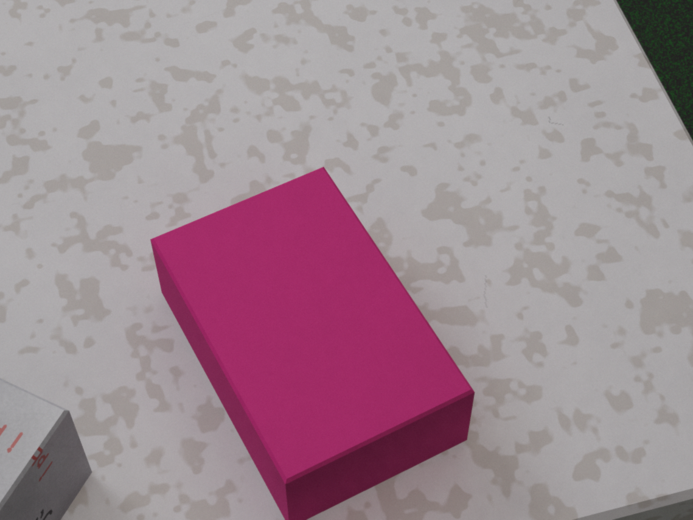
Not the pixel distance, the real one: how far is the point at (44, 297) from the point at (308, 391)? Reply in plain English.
About 9.5 cm apart.
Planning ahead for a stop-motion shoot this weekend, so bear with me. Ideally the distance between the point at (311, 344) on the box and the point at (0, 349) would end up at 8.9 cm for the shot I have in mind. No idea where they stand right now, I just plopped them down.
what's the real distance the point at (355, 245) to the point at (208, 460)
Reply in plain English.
It's about 6.9 cm.
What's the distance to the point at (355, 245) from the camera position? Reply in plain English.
It's 35.4 cm away.
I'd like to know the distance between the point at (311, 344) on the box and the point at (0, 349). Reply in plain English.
roughly 9.4 cm
